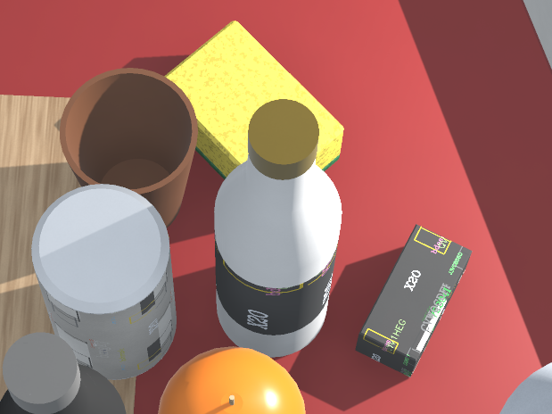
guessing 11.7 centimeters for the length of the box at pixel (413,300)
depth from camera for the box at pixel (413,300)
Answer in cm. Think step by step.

Physical size ≈ 7.4 cm
Opposite edges: (381, 362), (444, 237)
Size in the image = sqrt((444 - 381)^2 + (362 - 237)^2) = 140 px
Focal length ≈ 1780 px
Distance = focal length * physical size / size in the image = 1780 * 7.4 / 140 = 94.1 cm
